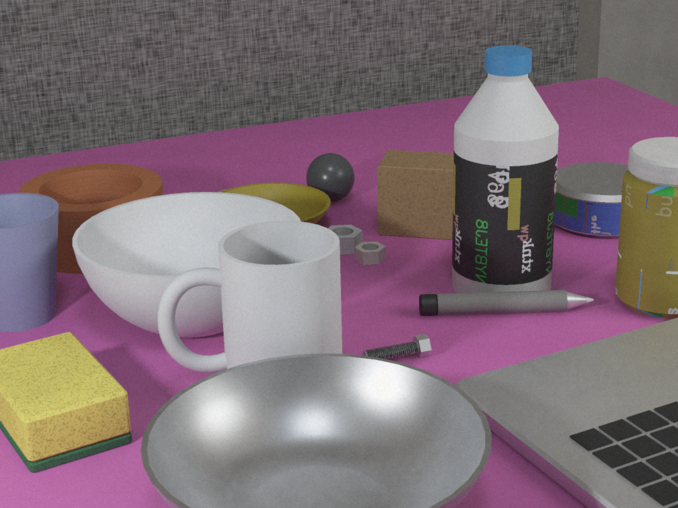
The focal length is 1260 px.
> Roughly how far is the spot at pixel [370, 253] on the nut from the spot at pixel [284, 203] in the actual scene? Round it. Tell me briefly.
0.13 m
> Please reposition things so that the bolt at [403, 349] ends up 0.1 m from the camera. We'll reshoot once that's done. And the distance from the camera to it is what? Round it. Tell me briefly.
0.77 m or so.
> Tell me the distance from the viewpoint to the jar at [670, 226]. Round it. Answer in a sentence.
The camera is 0.79 m from the jar at [670, 226].
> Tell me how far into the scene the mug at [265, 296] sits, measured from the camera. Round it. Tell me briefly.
0.68 m or so.
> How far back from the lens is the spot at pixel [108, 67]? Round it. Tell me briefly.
1.23 m.
